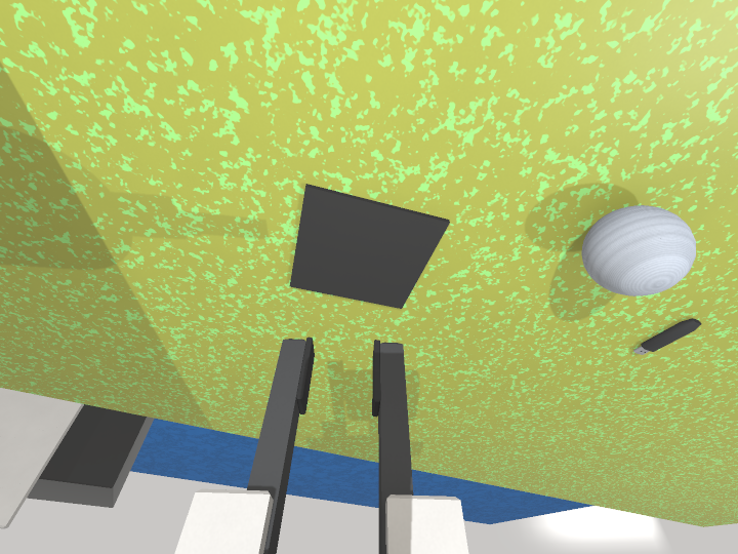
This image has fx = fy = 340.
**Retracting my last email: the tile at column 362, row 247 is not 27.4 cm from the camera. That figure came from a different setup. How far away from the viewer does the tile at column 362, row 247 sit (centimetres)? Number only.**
17.9

